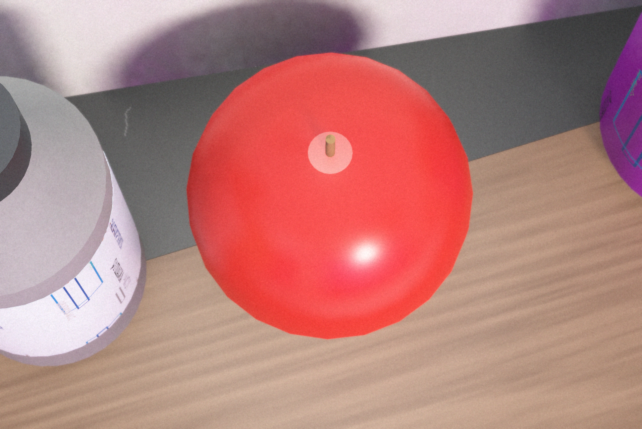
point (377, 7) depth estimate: 16.8 inches
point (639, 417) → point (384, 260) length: 4.1 inches
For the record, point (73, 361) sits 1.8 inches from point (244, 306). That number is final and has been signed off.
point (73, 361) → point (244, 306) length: 1.8 inches
